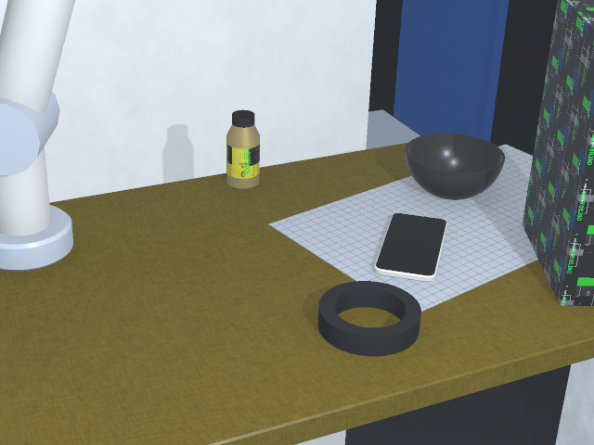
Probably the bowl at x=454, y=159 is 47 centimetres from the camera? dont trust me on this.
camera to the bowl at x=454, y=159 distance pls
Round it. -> 139 centimetres
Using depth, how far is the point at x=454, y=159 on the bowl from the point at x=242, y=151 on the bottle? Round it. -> 30 centimetres
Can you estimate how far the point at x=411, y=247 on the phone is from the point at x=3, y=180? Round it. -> 48 centimetres
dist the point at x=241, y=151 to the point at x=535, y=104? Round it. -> 297 centimetres
